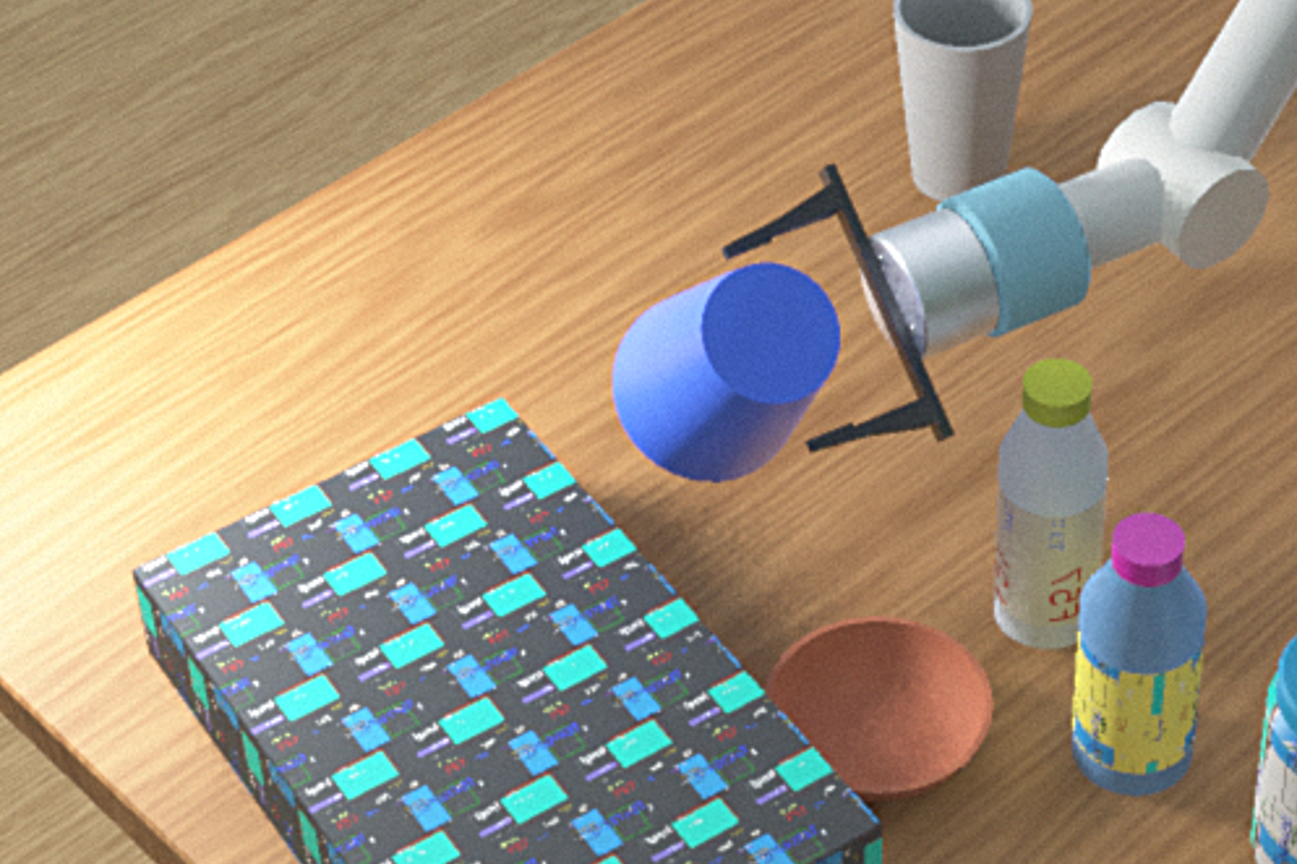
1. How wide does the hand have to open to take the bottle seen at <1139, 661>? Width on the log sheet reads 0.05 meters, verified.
0.05 meters
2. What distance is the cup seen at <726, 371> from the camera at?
1.4 meters
